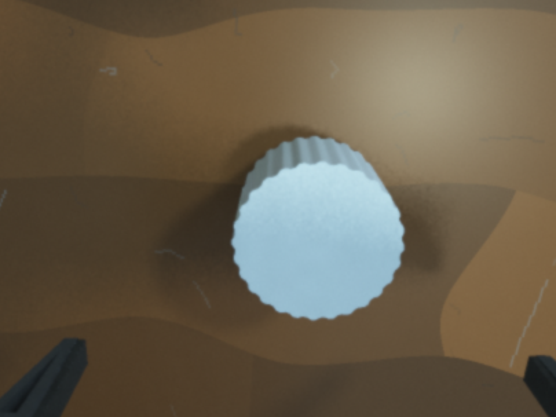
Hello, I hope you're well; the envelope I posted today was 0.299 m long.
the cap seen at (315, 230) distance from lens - 0.117 m.
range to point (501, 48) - 0.129 m.
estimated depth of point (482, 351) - 0.158 m.
